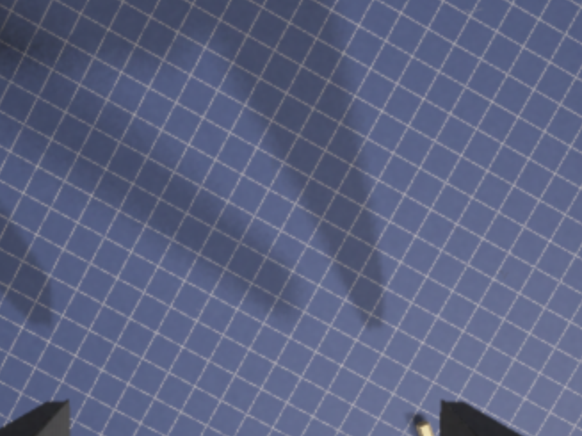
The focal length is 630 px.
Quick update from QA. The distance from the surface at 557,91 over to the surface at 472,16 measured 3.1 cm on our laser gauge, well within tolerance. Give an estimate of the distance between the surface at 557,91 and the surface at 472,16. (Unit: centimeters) 3.1 cm
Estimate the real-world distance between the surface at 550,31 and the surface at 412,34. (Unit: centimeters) about 3.8 cm
